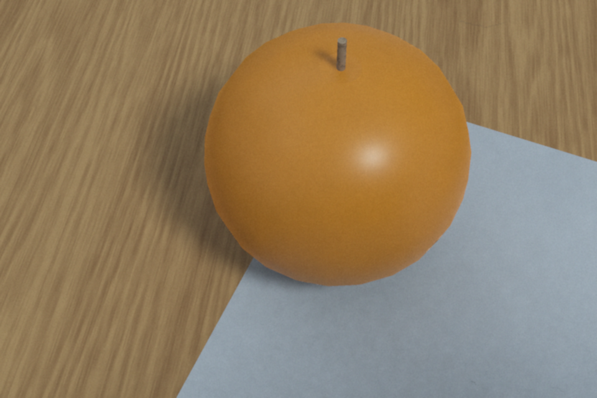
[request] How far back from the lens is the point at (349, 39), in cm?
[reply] It's roughly 23.5 centimeters from the lens.
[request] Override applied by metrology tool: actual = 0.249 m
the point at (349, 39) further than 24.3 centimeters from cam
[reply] yep
